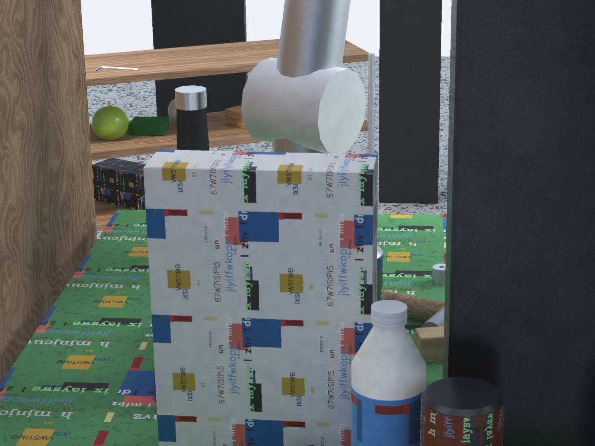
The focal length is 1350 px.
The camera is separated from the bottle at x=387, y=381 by 110 cm.
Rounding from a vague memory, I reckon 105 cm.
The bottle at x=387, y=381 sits 110 cm from the camera.
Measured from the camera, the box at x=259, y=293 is 116 cm away.
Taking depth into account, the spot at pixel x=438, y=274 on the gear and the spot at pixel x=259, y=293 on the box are 49 cm apart.
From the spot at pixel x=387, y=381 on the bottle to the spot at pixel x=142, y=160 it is 338 cm.
